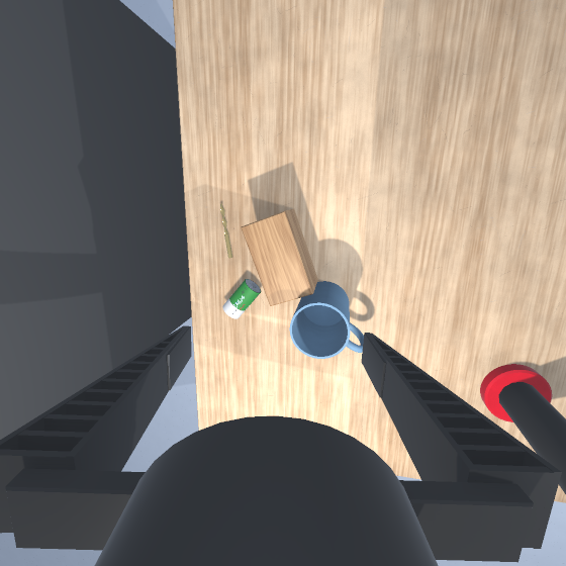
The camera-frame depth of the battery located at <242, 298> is 20 in.
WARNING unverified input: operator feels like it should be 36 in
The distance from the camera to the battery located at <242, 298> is 20 in.
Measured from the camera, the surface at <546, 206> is 16.9 in away.
